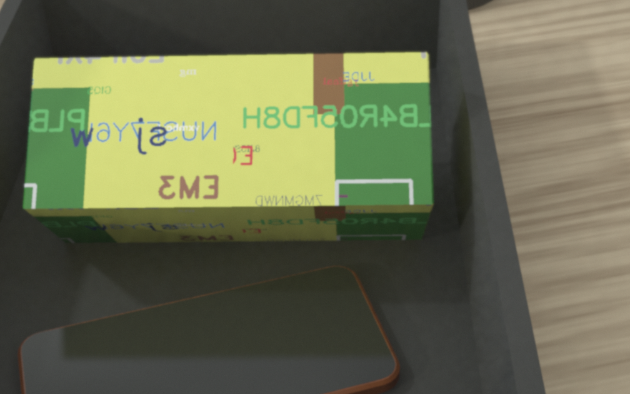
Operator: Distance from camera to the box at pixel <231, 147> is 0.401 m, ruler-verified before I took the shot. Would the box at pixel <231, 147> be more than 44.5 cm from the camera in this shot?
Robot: No.
